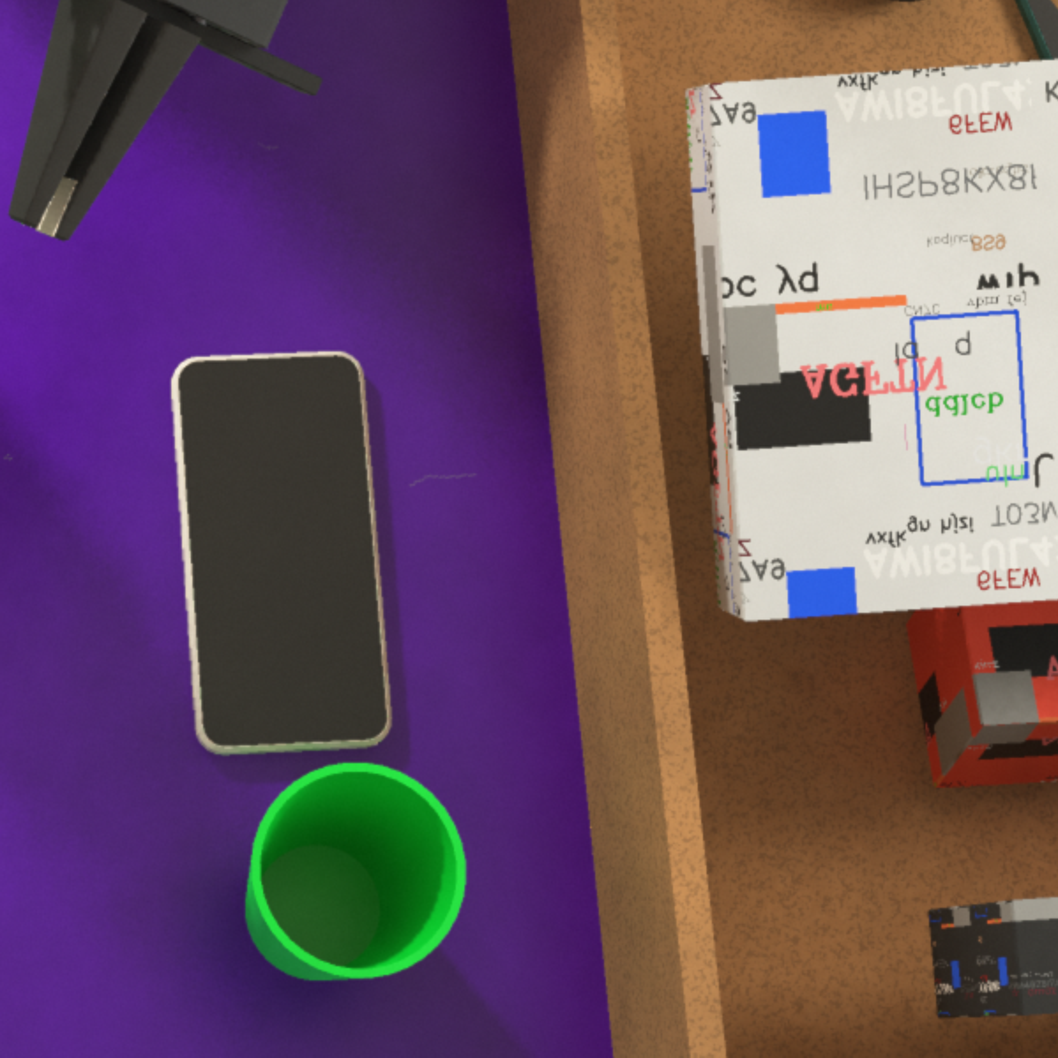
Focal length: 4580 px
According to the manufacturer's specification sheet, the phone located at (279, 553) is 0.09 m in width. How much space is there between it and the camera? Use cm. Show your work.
Physical size ≈ 9.0 cm (from the question)
Edges: (184, 559), (377, 545)
Size in pixels = √((377 - 184)² + (559 - 545)²) = 194 px
Depth = focal length × physical size / size in pixels = 4580 × 9.0 / 194 = 212.5 cm
